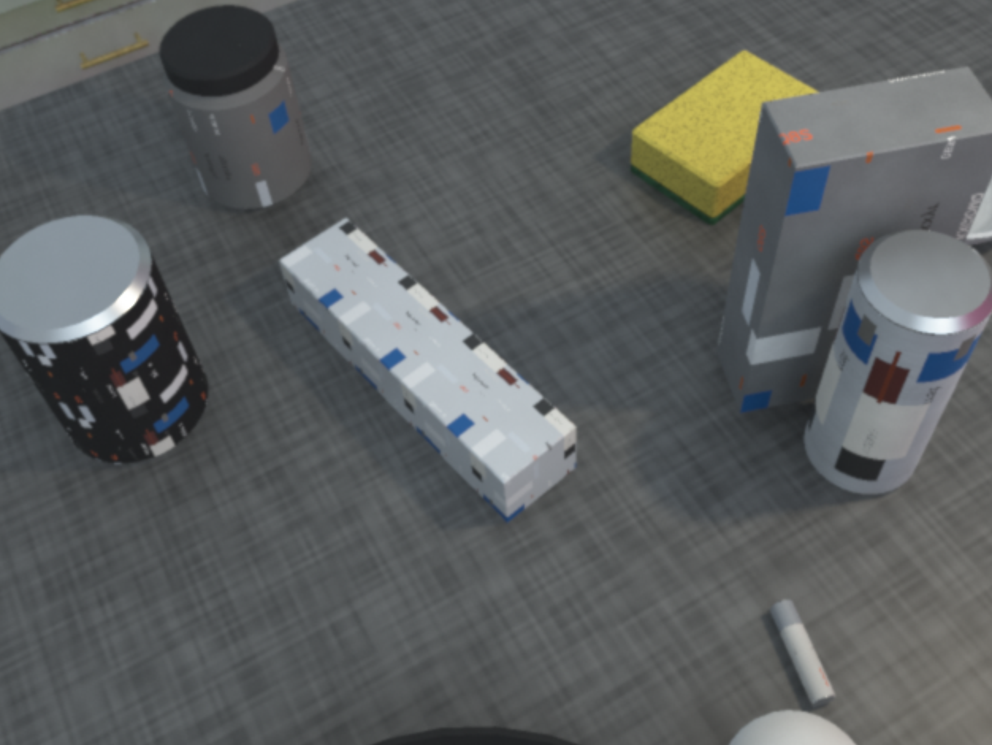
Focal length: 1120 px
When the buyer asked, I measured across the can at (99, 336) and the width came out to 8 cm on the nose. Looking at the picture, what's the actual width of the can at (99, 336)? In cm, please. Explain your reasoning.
Real size = 8.0 cm, as given
There's nothing to calculate: the width is 8.0 cm.
